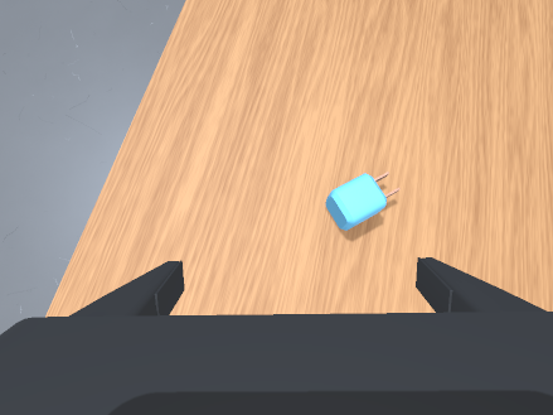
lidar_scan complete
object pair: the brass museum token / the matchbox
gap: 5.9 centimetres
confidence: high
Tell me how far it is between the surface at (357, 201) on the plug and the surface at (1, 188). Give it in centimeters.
about 22.5 cm
